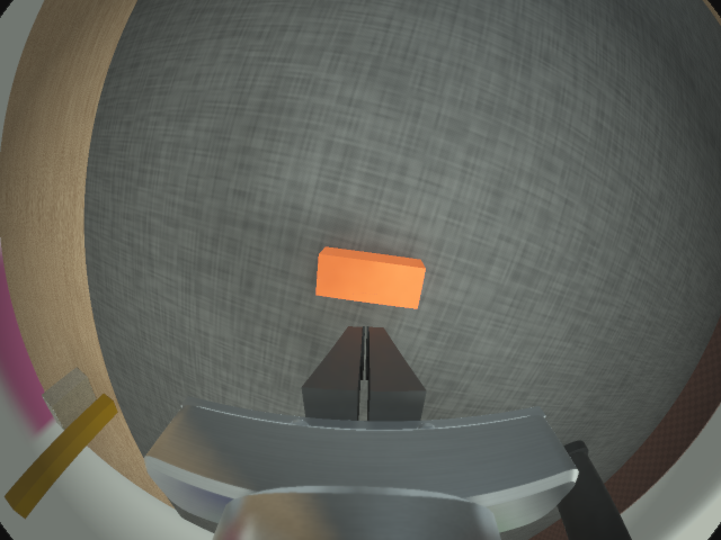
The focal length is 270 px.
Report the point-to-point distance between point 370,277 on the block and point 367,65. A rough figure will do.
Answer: 16 cm
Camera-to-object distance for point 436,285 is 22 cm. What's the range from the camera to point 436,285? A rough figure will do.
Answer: 22 cm
